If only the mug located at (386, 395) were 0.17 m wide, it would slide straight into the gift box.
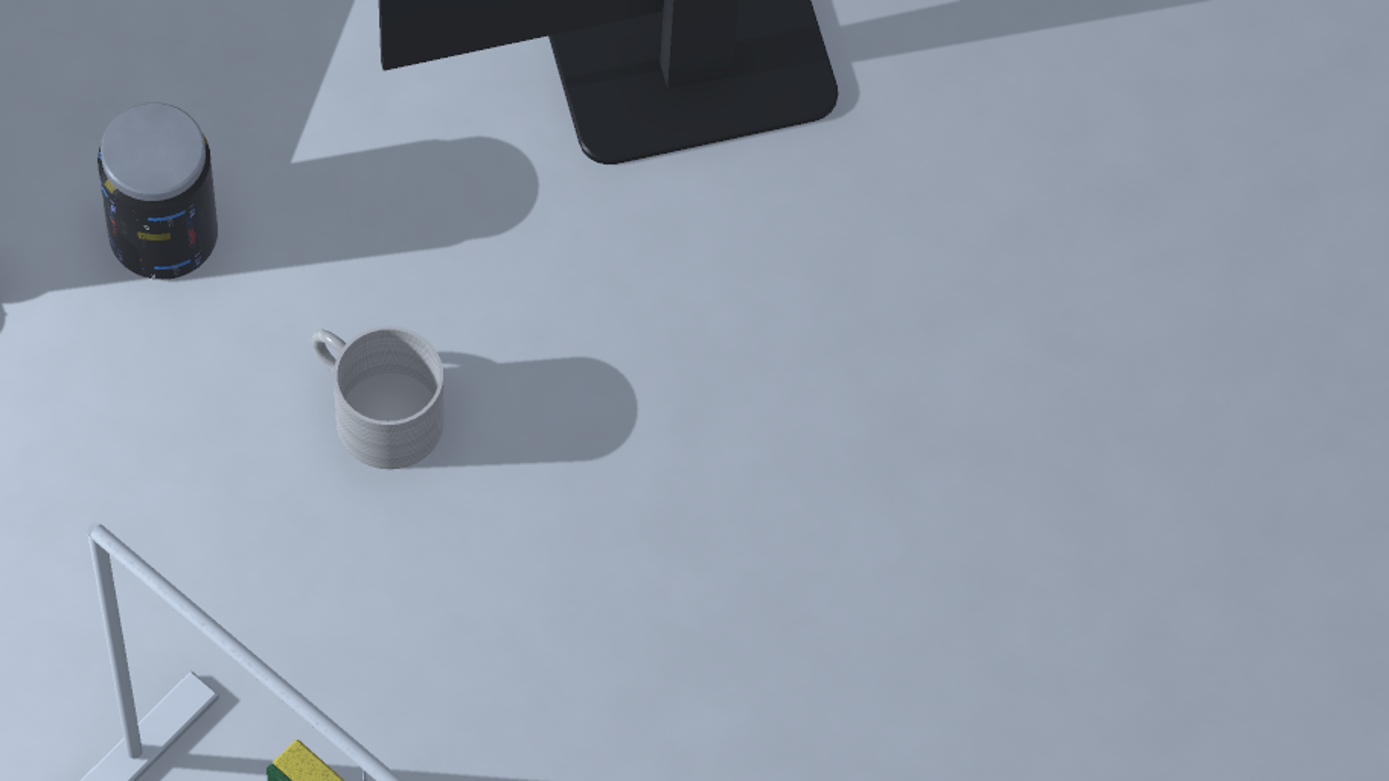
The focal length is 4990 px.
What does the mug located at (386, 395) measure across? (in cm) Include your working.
Depth ≈ 402.3 cm
Opposite edges: (335, 401), (443, 393)
Apparent size = √((443 - 335)² + (401 - 393)²) = 108 px
Physical size = depth · apparent size / focal length = 402.3 · 108 / 4990 = 8.7 cm
